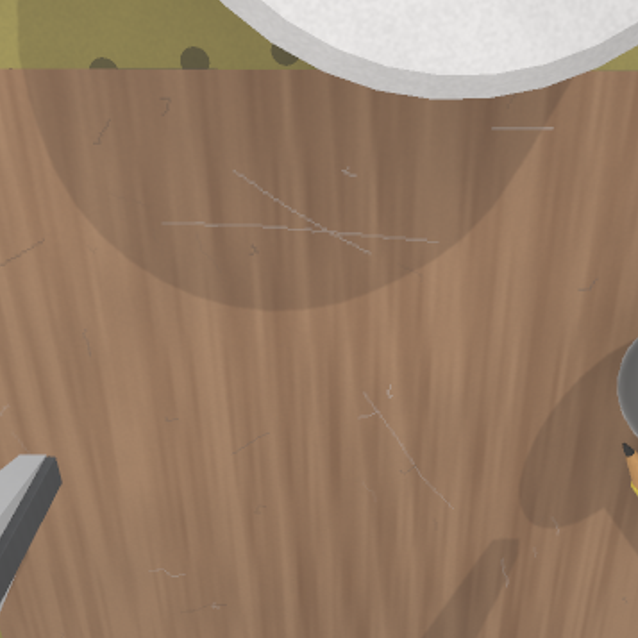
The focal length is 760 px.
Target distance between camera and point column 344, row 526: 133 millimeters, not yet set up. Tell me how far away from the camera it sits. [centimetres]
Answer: 17.8 cm
